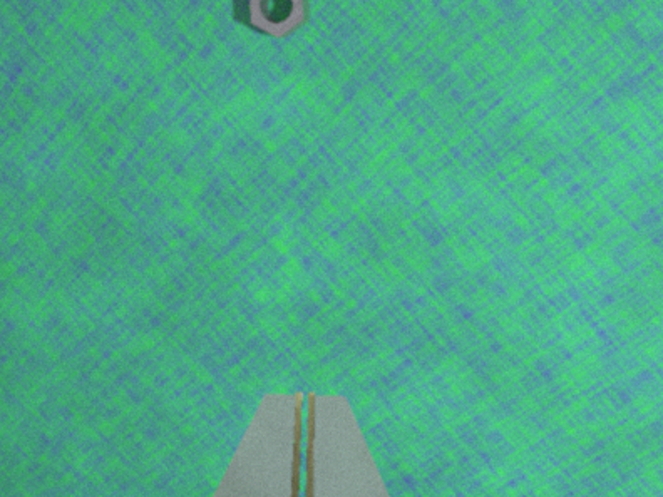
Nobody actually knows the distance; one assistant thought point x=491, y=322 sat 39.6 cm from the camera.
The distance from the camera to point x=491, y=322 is 36.8 cm.
